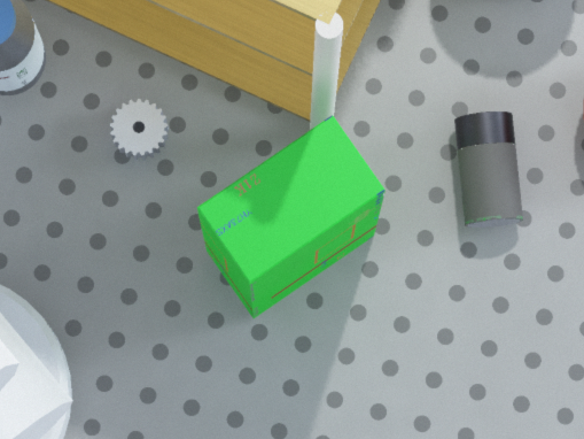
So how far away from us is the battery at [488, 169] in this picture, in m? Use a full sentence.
The depth of the battery at [488, 169] is 1.56 m.
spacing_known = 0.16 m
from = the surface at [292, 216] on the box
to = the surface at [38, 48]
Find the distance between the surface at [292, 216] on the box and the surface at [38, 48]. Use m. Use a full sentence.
Measured in 3D, the distance from the surface at [292, 216] on the box to the surface at [38, 48] is 0.16 m.
